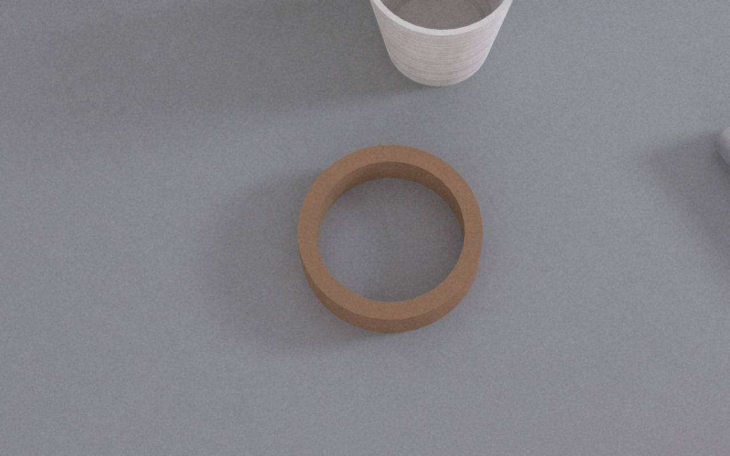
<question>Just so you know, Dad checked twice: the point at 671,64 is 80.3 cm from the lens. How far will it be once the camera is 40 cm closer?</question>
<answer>40.3 cm</answer>
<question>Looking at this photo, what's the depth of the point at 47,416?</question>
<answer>approximately 75.8 cm</answer>
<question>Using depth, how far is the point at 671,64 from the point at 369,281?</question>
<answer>approximately 15.1 cm</answer>
